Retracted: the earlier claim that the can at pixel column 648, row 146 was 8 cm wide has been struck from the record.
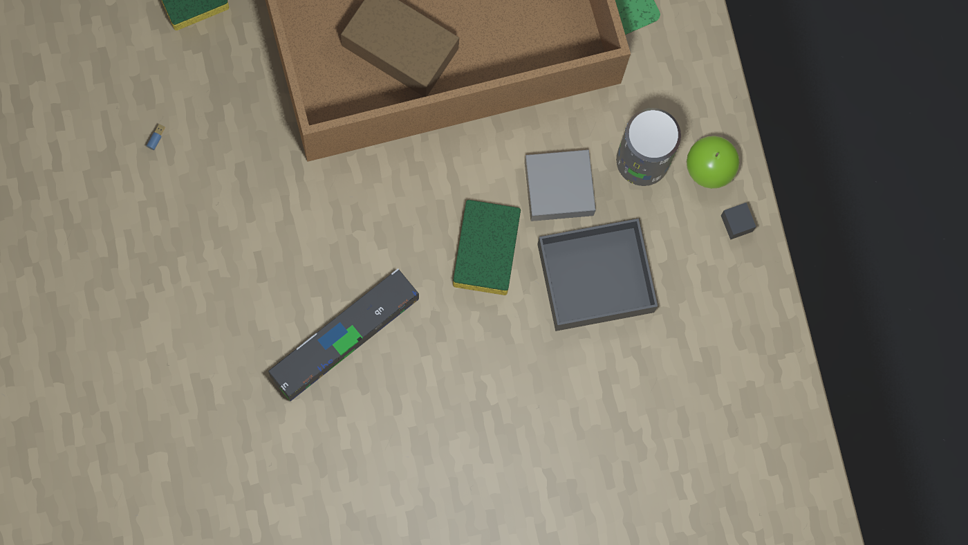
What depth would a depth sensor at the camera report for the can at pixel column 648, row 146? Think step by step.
Actual size: about 6.3 cm
Opposite edges: (623, 136), (672, 158)
Size in the image = sqrt((672 - 623)^2 + (158 - 136)^2) = 54 px
Focal length: about 2240 px
Distance from the camera = focal length * actual size / size in the image = 2240 * 6.3 / 54 = 261.3 cm
